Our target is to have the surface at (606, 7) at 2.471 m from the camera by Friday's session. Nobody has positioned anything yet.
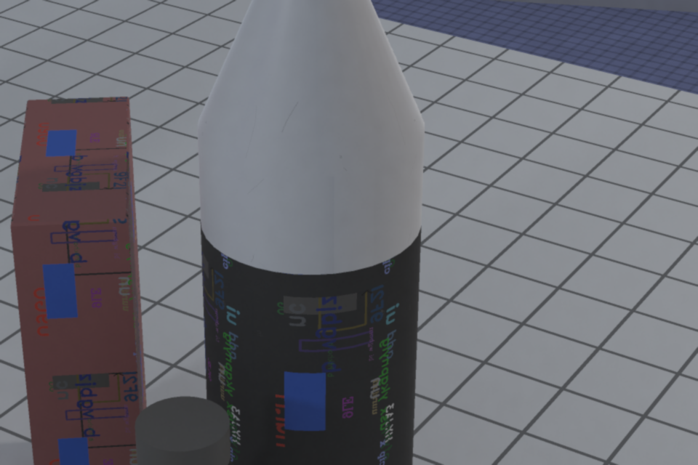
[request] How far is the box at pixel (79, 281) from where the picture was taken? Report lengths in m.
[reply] Around 0.572 m.
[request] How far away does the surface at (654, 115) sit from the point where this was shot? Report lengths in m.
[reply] Around 1.013 m.
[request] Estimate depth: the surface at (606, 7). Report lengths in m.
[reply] Around 3.587 m.
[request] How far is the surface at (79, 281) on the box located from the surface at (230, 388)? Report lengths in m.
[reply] Around 0.064 m.
